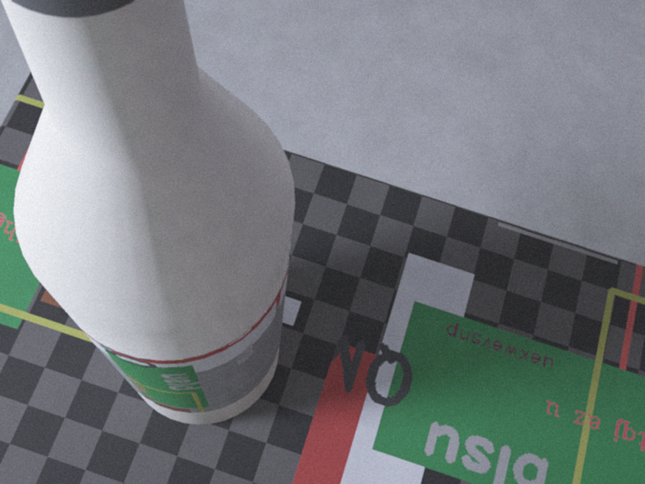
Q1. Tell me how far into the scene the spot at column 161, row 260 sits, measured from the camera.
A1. It's about 17.7 cm away.

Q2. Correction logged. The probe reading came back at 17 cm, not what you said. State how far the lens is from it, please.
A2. Based on your figure, 17 cm.

